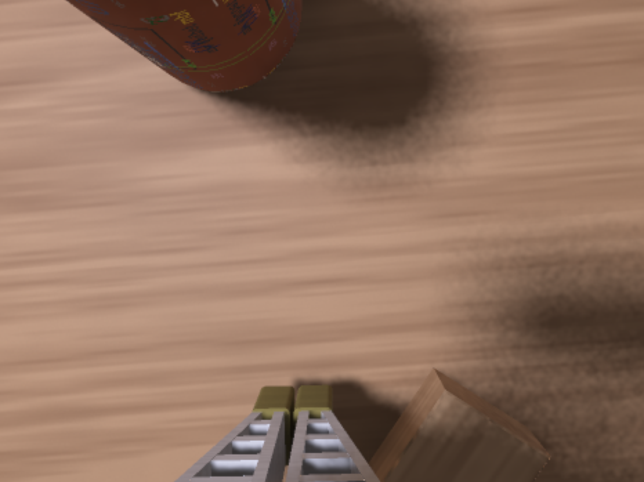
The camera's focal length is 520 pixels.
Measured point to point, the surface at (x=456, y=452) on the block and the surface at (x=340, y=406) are 4.2 centimetres apart.
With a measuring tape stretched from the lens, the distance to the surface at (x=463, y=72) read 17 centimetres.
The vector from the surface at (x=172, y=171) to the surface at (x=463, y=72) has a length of 10.2 centimetres.
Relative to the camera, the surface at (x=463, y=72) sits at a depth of 17 centimetres.
